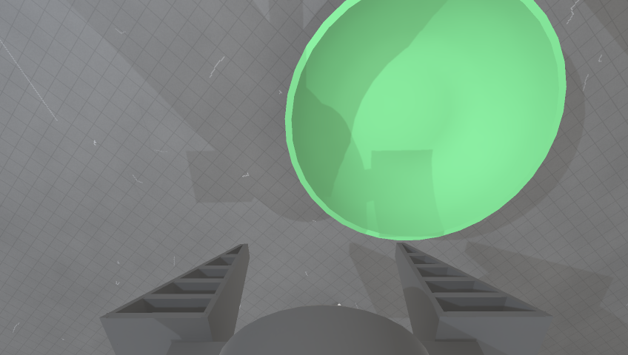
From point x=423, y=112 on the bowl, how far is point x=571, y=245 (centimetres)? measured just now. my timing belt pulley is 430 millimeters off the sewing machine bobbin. 14.6 cm or so.
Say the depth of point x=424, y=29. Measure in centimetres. The camera is 15 cm from point x=424, y=29.
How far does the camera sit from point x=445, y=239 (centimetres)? It's about 20.9 cm away.
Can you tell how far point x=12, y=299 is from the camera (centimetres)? Maybe 23.4 cm.
